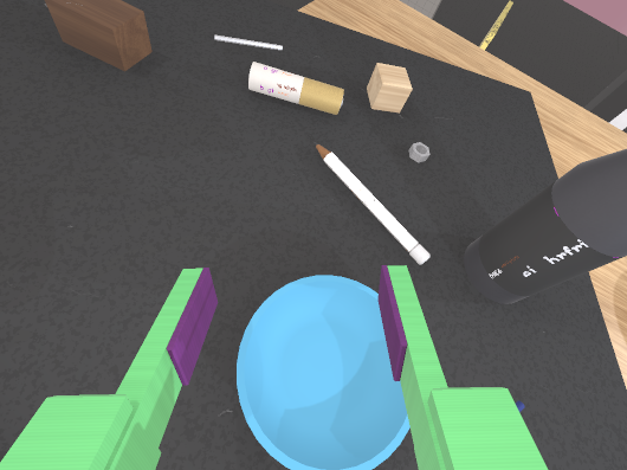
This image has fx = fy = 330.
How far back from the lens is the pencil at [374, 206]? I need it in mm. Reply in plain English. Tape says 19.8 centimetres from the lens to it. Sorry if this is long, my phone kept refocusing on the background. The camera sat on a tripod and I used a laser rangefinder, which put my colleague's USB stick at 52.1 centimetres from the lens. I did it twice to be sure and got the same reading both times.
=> The pencil at [374, 206] sits 198 millimetres from the camera.
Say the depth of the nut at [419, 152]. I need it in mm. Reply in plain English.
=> The range from the camera to the nut at [419, 152] is 241 millimetres.
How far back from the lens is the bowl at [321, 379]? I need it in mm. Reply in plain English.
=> The scene depth at the bowl at [321, 379] is 148 millimetres.
